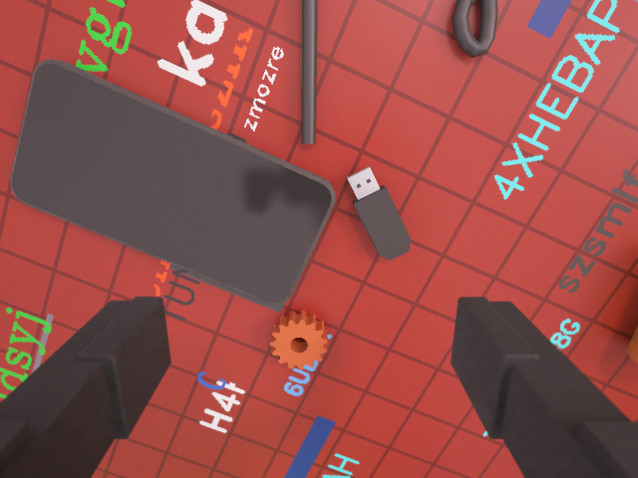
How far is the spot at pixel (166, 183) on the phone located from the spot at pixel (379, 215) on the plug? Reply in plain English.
Estimated: 0.104 meters.
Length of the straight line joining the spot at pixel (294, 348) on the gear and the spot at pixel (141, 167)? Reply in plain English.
The distance is about 0.121 meters.
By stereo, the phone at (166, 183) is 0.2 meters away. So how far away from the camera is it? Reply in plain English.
You said it's 0.2 meters.
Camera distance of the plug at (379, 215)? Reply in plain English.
0.202 meters.
